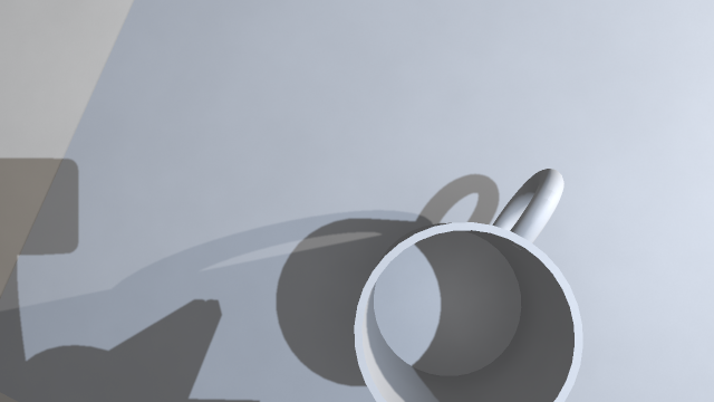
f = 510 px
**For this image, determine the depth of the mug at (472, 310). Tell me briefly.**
Close to 28 centimeters.

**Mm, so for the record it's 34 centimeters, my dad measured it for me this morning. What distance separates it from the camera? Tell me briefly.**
34 centimeters.

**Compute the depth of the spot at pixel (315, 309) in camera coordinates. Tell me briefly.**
Depth: 35 centimeters.

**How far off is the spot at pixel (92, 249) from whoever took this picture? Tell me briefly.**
37 centimeters.

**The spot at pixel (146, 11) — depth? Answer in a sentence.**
The depth is 37 centimeters.

